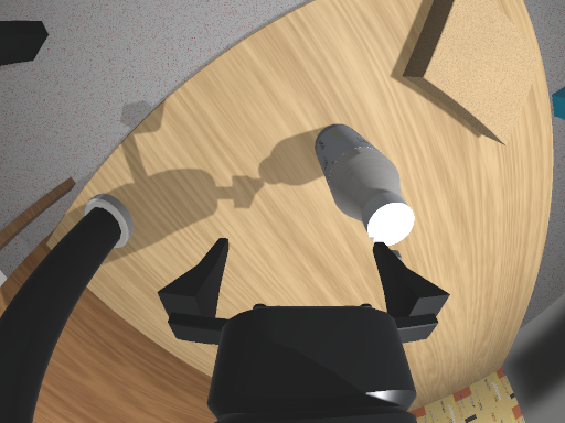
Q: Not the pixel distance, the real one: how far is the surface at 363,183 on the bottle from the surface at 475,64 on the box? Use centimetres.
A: Approximately 20.4 centimeters
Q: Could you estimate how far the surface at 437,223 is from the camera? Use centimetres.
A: Approximately 33.5 centimeters
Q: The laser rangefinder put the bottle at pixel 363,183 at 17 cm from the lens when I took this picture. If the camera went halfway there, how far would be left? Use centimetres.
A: 8.5 centimeters
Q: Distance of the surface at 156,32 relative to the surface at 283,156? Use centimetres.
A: Approximately 132.1 centimeters
